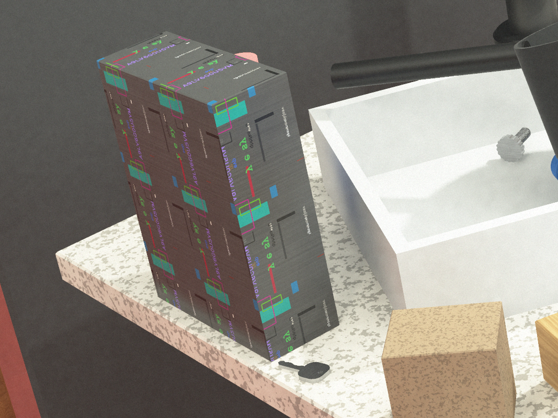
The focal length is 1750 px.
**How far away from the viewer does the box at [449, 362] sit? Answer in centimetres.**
111.6

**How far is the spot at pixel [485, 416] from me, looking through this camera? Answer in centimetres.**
113

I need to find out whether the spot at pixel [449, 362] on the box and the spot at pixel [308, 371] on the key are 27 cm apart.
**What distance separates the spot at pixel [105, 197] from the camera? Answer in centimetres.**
168

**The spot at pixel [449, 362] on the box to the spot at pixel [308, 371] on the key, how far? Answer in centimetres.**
17.3

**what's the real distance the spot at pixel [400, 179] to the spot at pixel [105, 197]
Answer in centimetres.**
31.6

